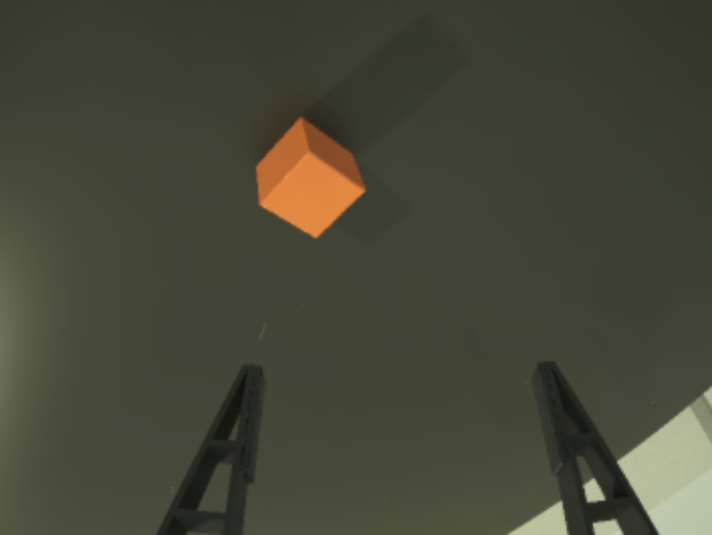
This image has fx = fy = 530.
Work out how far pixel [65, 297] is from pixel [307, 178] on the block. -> Just about 147 millimetres.
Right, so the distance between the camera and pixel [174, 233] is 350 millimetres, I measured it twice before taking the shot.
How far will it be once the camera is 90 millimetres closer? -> That would be 260 millimetres.
